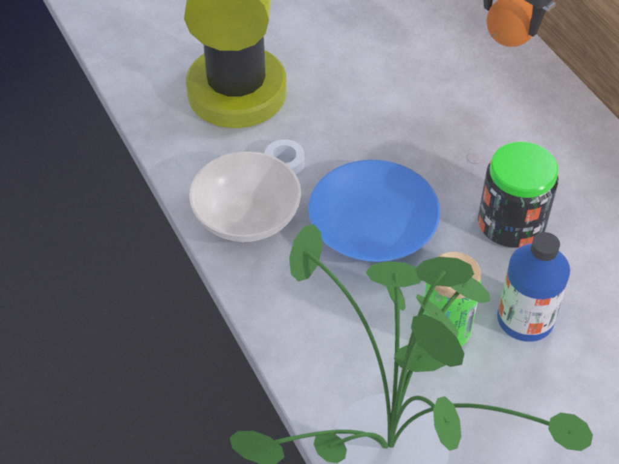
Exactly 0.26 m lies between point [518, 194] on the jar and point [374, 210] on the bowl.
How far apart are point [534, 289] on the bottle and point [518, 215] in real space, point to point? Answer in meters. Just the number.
0.18
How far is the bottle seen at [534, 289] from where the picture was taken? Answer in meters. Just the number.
1.59
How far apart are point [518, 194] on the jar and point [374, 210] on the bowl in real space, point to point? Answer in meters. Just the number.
0.26
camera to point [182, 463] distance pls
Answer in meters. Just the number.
2.54
